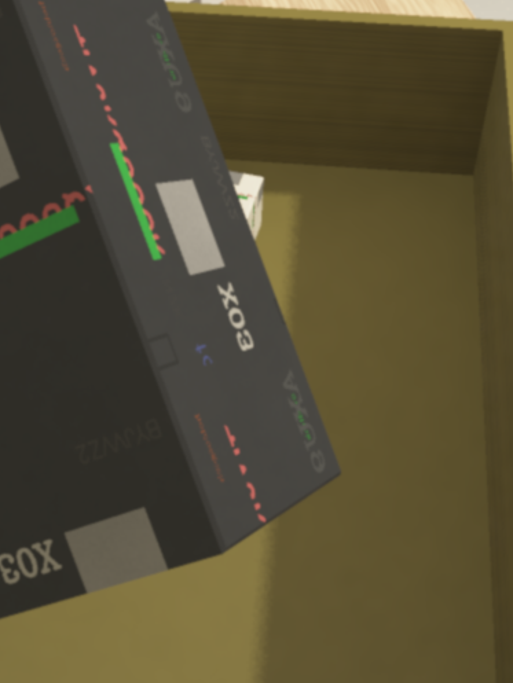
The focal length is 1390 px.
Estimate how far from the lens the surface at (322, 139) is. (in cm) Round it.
60 cm.

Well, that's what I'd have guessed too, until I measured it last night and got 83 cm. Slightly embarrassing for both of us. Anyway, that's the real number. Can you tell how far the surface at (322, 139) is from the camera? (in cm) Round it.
83 cm.

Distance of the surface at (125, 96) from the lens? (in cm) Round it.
36 cm.

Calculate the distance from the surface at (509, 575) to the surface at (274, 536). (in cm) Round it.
11 cm.

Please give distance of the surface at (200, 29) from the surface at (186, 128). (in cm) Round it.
41 cm.

